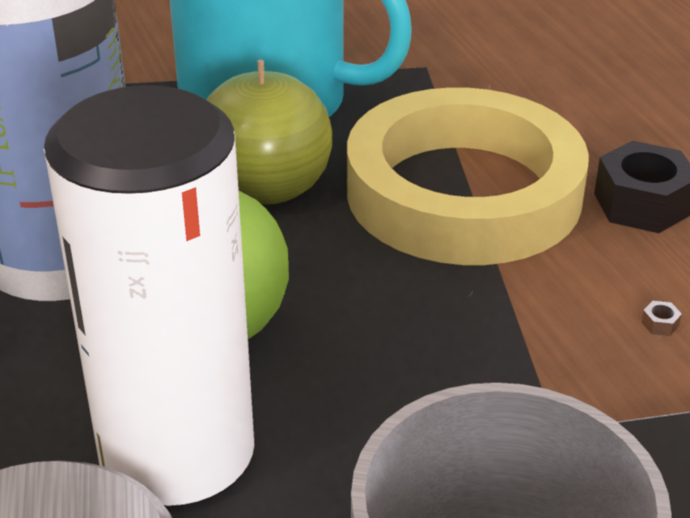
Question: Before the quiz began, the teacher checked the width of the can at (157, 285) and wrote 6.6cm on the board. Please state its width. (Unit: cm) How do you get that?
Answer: Physical span = 6.6 cm, as given
So the width is 6.6 cm.
